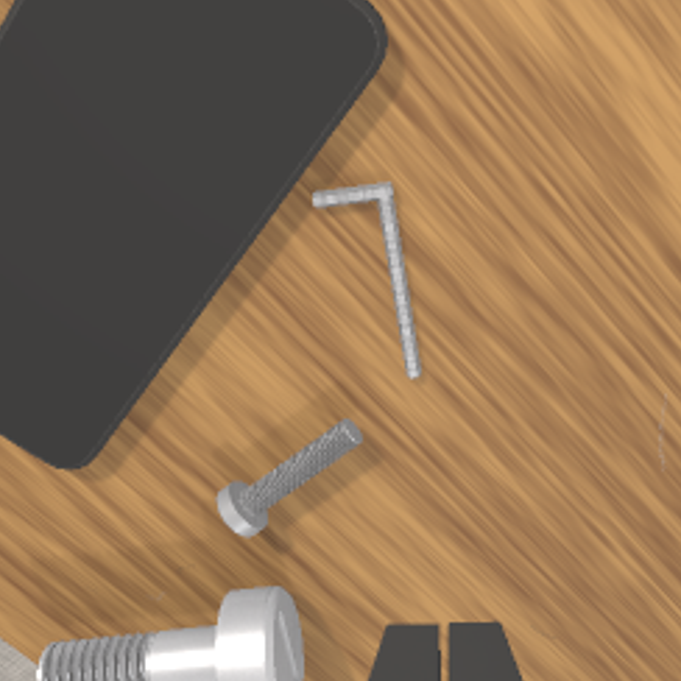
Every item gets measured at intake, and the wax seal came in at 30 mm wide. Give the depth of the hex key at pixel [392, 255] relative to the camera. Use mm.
Roughly 240 mm.
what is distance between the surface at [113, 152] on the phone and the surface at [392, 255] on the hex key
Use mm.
Roughly 68 mm.
